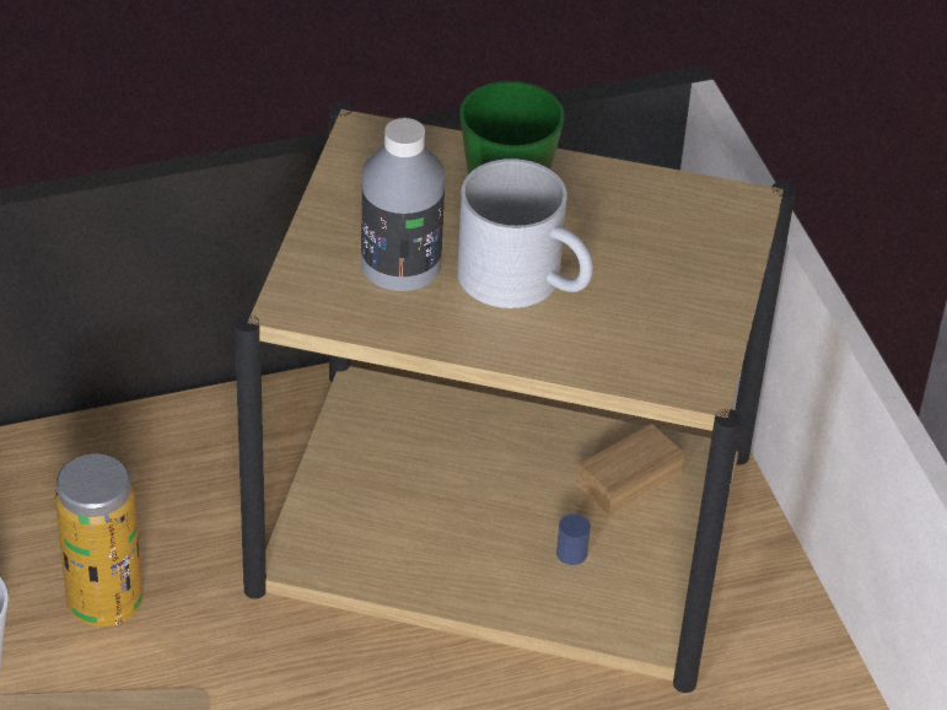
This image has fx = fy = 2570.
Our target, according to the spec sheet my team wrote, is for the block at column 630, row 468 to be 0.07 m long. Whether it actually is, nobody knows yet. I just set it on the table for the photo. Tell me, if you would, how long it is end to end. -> about 0.09 m
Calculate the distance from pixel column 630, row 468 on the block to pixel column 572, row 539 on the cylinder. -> about 0.1 m
